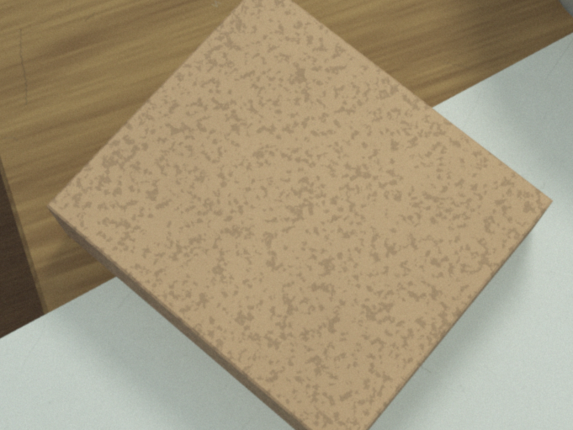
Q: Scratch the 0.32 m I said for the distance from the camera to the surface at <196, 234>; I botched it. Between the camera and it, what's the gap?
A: About 0.377 m
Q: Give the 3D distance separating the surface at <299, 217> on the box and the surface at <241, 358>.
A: About 0.051 m
